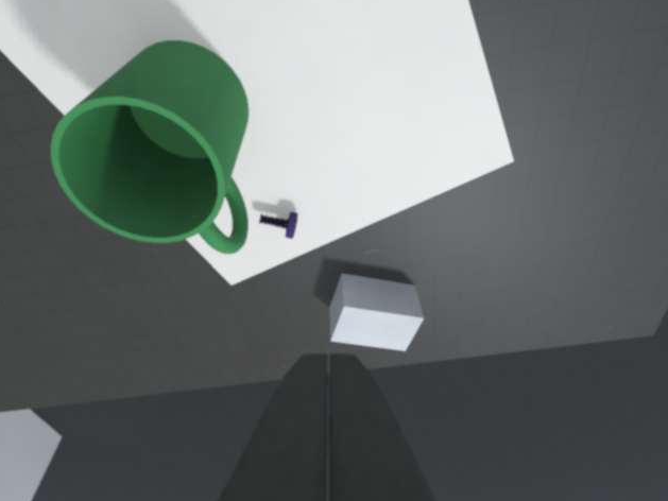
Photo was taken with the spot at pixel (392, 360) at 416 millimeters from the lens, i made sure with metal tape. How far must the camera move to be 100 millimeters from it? 316 millimeters.
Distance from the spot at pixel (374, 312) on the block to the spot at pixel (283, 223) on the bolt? Approximately 96 millimeters.
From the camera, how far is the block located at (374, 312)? Approximately 316 millimeters.
